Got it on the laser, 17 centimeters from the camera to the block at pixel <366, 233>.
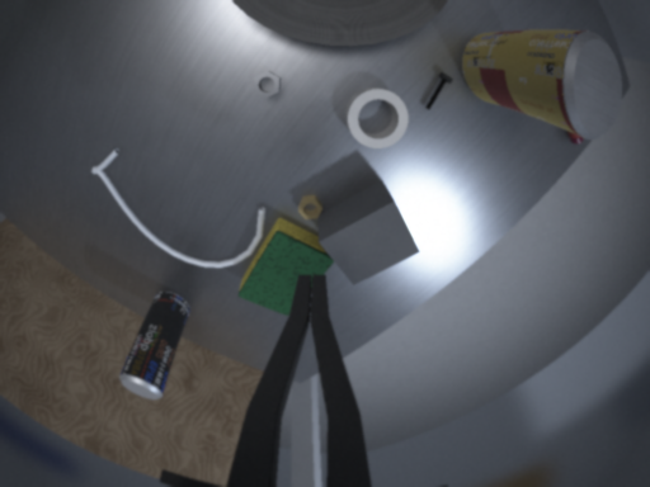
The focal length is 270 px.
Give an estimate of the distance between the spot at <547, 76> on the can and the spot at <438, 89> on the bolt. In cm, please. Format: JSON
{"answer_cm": 8}
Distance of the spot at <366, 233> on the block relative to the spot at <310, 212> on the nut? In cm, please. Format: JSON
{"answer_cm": 4.7}
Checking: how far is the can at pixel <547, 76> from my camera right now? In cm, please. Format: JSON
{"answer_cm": 7}
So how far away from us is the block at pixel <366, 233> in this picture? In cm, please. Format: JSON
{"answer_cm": 17}
